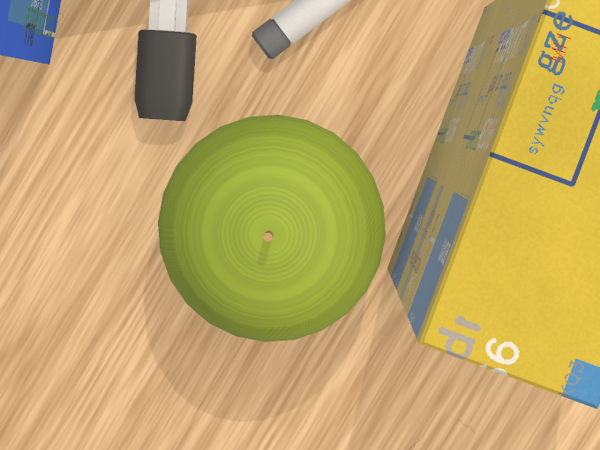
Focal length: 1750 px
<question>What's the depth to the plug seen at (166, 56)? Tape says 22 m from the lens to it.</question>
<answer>I think there's been a mix-up: it looks like 21.6 in, not 22 m.</answer>
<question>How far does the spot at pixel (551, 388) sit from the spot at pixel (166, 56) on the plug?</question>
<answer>It's about 8.5 in.</answer>
